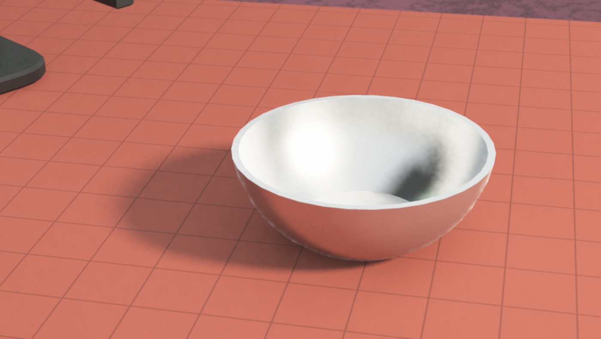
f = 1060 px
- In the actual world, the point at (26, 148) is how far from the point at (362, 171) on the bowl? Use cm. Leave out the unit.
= 17.4
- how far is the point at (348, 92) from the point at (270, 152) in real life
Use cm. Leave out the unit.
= 13.8
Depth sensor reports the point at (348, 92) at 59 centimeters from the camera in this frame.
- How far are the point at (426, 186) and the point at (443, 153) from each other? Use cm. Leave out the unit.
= 1.6
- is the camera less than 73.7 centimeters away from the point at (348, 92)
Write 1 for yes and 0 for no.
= 1
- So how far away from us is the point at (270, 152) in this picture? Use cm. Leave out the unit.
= 46.4
